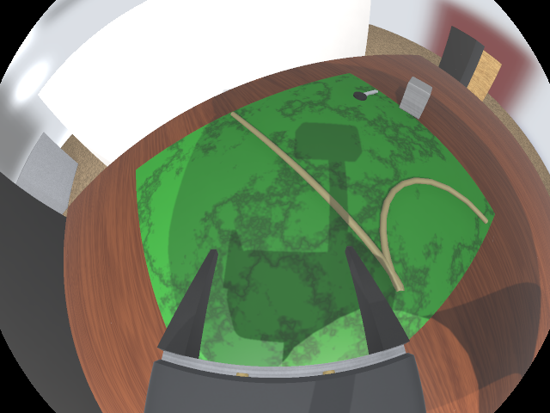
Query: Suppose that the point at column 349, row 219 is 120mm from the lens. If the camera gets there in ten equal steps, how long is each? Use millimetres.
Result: 12mm
